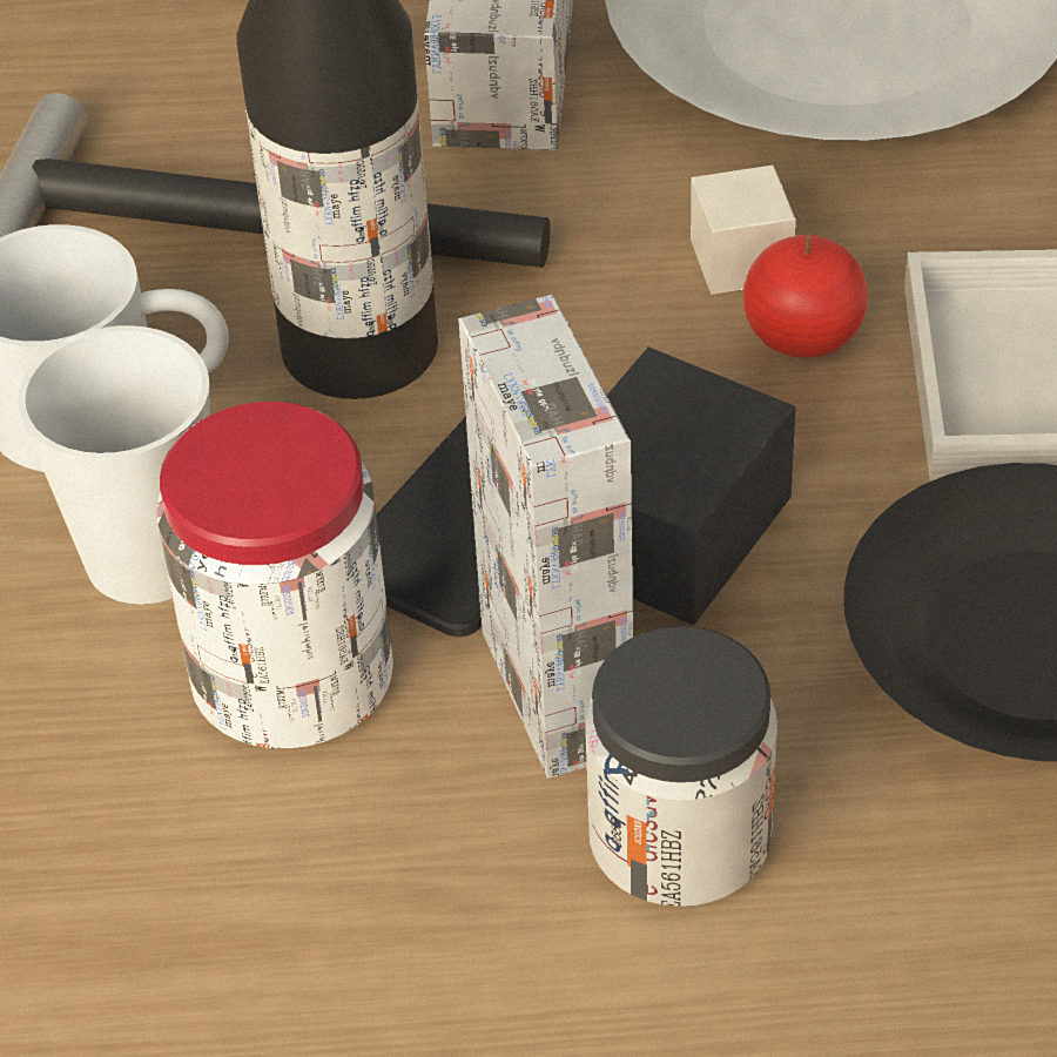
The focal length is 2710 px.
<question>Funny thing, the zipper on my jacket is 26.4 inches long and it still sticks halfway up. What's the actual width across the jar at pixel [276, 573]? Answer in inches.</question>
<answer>3.3</answer>
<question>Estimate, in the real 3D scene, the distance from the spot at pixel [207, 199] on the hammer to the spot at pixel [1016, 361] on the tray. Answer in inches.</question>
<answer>16.1</answer>
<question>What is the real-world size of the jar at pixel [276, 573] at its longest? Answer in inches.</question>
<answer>5.8</answer>
